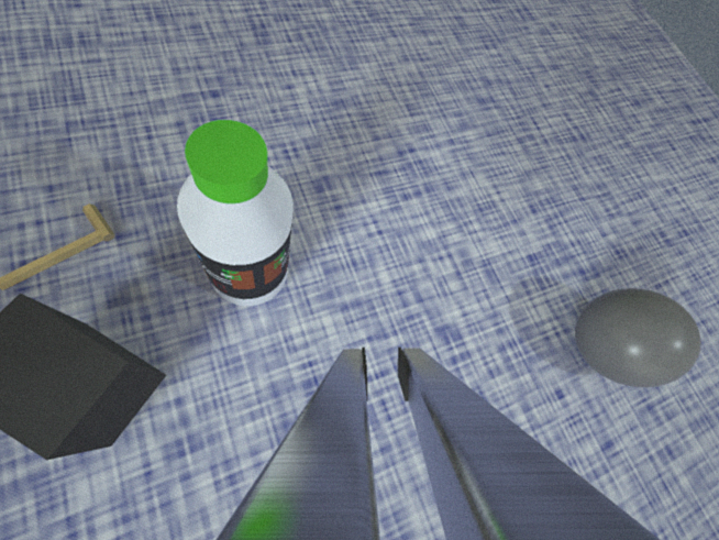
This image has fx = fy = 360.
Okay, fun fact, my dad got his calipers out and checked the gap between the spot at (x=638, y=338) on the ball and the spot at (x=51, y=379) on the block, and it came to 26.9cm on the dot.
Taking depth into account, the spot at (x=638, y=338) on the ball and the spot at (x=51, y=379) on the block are 26.9cm apart.
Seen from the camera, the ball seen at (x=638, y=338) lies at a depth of 19.5cm.
